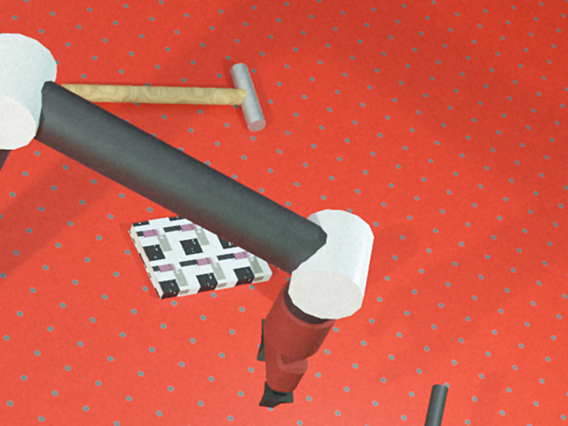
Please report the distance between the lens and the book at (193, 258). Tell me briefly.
Around 246 cm.
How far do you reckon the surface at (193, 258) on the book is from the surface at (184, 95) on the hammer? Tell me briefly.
About 29 cm.
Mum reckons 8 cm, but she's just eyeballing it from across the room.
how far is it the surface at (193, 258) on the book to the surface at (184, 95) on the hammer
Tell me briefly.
Around 29 cm, point to point.
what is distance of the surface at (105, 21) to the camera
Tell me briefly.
270 cm.
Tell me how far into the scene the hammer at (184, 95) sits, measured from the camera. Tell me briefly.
Depth: 264 cm.
